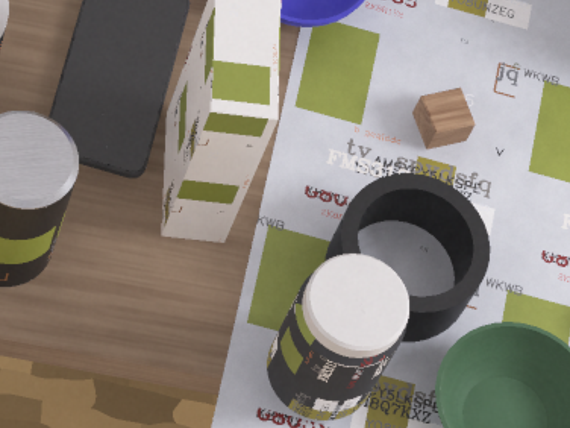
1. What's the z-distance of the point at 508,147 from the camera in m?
About 2 m
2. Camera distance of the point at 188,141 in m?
About 1.84 m
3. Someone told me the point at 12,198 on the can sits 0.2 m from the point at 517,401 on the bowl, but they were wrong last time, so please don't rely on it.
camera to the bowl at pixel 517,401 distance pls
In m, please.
About 1.91 m
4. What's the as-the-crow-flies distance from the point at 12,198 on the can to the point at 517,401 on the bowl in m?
About 0.37 m
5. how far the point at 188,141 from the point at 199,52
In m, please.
About 0.06 m
